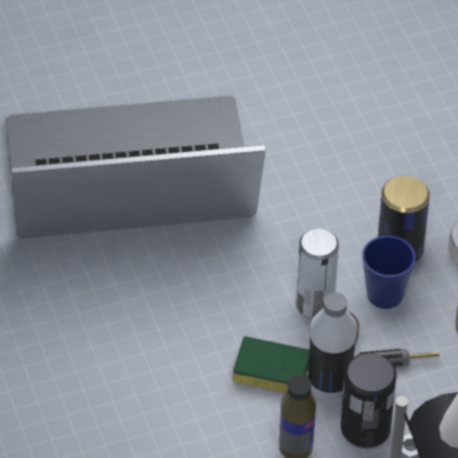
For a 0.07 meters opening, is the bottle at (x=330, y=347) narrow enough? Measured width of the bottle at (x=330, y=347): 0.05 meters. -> Yes.
